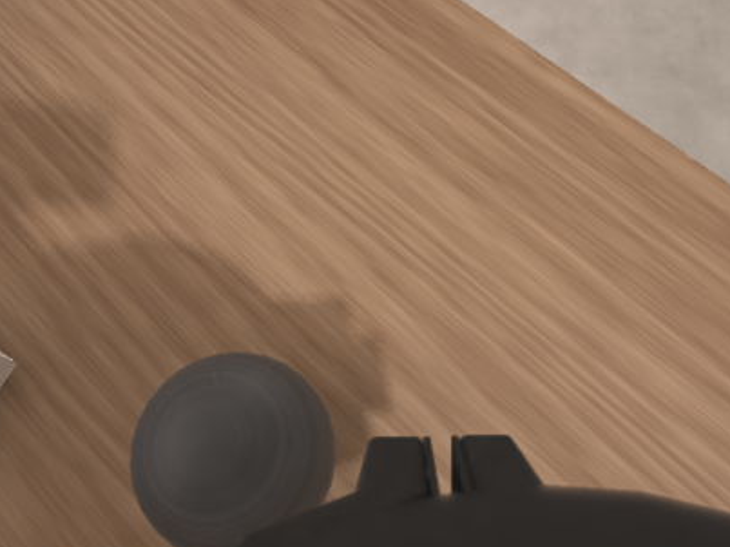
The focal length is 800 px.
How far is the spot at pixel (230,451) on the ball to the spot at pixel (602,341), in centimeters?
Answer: Going straight from the spot at pixel (230,451) on the ball to the spot at pixel (602,341) covers 12.4 centimeters.
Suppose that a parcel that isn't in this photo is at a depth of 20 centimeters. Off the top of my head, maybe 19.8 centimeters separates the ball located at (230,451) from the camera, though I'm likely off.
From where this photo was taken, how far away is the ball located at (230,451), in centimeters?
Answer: The depth at the ball located at (230,451) is 20.2 centimeters.
